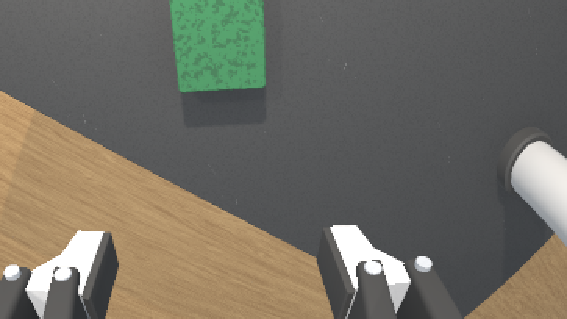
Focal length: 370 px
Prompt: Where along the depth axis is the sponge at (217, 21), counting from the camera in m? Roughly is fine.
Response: ~0.25 meters

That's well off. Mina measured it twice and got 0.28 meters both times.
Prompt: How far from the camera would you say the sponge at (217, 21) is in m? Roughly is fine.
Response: 0.28 meters

